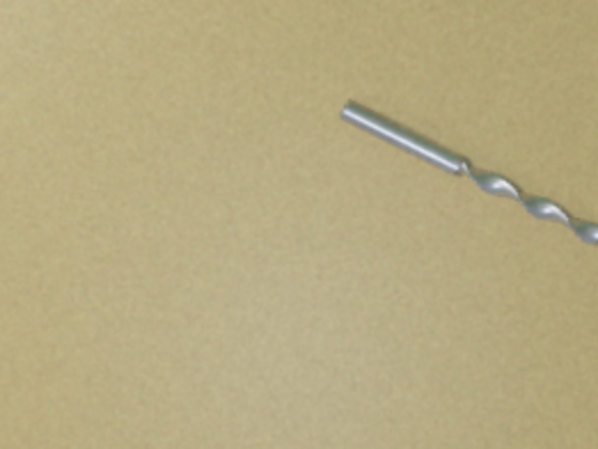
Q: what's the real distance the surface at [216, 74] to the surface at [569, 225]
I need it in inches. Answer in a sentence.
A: Going straight from the surface at [216, 74] to the surface at [569, 225] covers 3.7in.
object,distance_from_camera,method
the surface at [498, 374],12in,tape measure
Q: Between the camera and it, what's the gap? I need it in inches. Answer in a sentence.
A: In camera coordinates, the surface at [498, 374] has a depth of 12in.
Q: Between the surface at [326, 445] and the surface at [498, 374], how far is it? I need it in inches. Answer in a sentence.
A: The surface at [498, 374] and the surface at [326, 445] are 2in apart.
